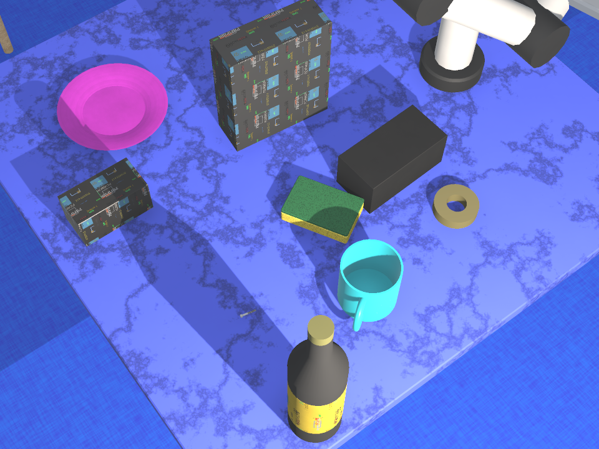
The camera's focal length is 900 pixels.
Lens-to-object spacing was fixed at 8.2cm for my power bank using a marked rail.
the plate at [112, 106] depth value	152.9cm
